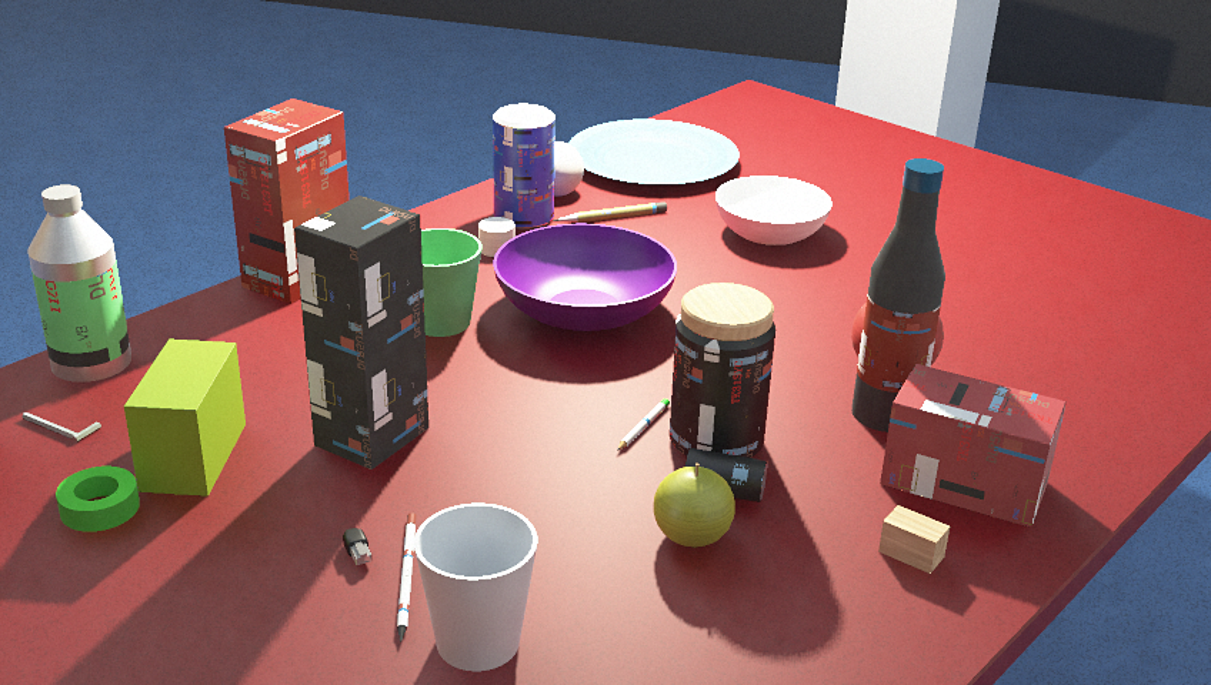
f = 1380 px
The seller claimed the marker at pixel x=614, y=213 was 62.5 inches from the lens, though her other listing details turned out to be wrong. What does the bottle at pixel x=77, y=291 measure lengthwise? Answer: about 6.8 inches
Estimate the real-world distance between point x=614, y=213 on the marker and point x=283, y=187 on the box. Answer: about 15.4 inches
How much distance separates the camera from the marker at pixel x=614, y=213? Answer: about 60 inches
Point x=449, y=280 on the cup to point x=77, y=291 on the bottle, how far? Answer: about 12.4 inches
